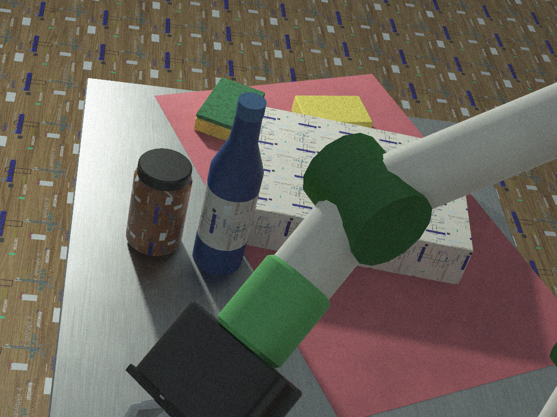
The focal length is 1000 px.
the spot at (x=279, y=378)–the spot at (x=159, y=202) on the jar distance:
51.1cm
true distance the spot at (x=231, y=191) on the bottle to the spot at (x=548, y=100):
48.9cm
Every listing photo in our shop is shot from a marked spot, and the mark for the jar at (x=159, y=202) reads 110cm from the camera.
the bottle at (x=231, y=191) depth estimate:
107.7cm
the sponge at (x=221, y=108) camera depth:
135.6cm
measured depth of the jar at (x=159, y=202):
110cm
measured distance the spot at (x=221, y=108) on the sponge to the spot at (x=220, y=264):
28.8cm
